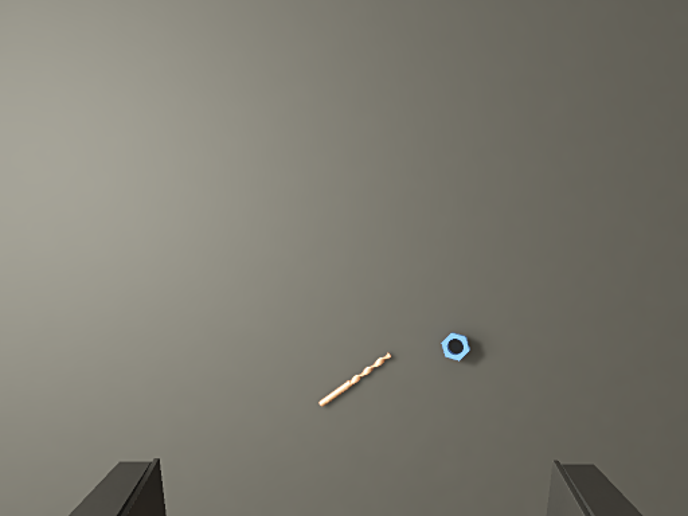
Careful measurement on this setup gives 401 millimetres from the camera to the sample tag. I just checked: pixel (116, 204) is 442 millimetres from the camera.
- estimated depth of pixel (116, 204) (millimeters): 442
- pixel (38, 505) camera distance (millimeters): 443
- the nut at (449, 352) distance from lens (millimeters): 341
